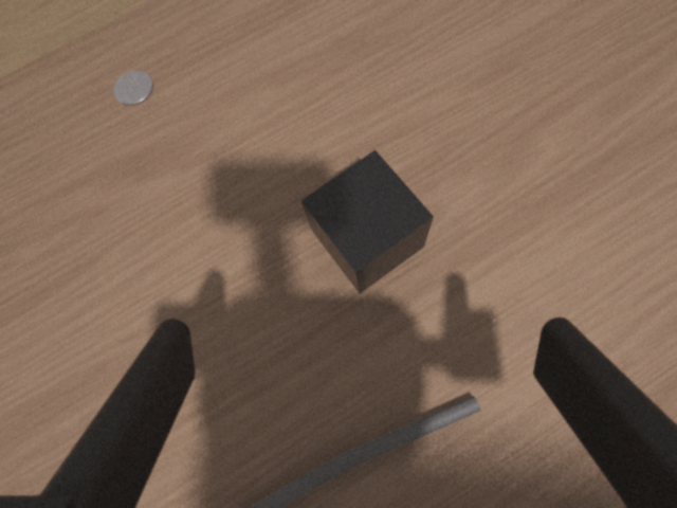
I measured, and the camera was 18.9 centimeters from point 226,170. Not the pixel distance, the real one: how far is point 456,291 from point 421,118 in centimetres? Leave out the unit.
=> 7.6
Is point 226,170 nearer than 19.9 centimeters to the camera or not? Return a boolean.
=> true
